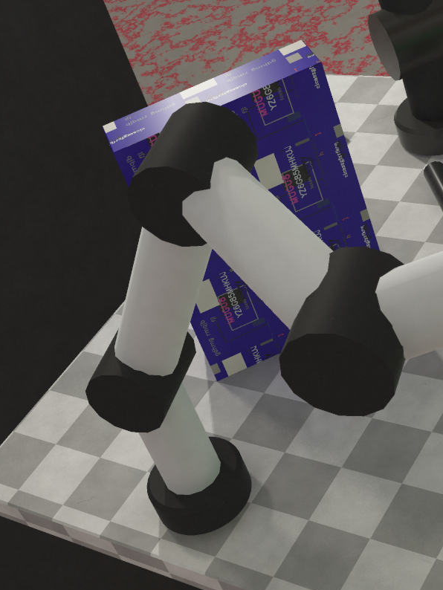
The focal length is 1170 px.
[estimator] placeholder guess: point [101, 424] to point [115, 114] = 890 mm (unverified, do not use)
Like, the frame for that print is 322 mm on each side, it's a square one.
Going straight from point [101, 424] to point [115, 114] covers 712 mm.
